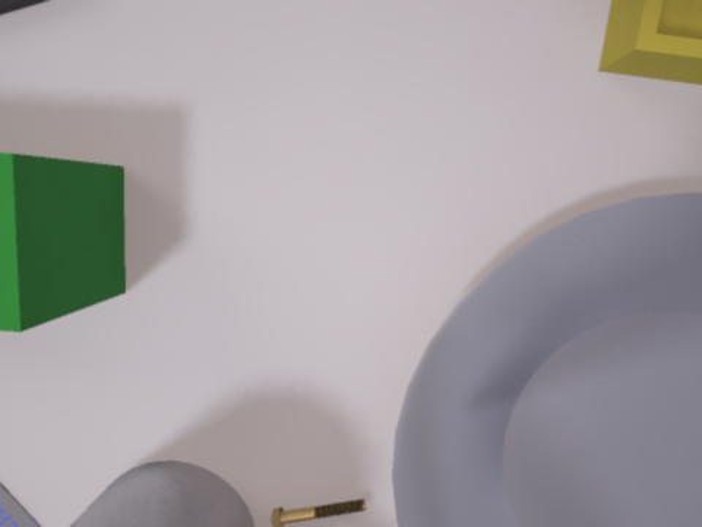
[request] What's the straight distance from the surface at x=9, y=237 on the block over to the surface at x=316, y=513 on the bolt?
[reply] 14.6 cm
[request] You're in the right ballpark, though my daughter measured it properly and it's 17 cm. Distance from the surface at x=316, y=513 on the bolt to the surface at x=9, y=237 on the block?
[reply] 17 cm
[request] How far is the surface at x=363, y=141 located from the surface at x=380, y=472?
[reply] 15.4 cm
